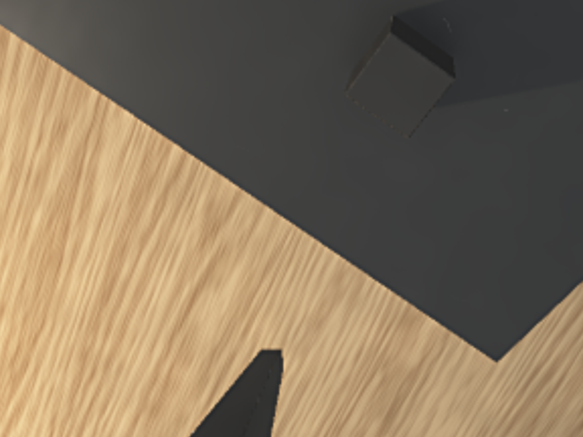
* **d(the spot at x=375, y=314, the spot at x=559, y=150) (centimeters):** 15.4
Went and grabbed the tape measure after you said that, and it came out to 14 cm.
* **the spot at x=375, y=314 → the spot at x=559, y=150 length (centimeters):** 14
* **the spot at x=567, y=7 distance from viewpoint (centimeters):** 32.2
